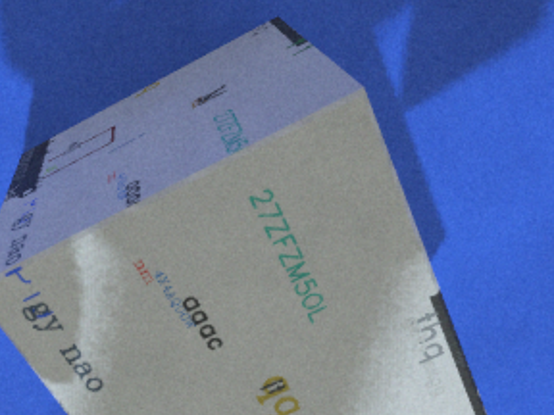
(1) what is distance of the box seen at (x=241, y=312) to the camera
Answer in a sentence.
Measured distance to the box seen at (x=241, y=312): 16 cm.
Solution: The camera is separated from the box seen at (x=241, y=312) by 16 cm.
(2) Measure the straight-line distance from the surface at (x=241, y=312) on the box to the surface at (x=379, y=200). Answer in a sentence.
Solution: From the surface at (x=241, y=312) on the box to the surface at (x=379, y=200) it is 3.8 cm.
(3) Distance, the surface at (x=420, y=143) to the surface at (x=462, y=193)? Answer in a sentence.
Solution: A straight line from the surface at (x=420, y=143) to the surface at (x=462, y=193) would be 2.6 cm long.
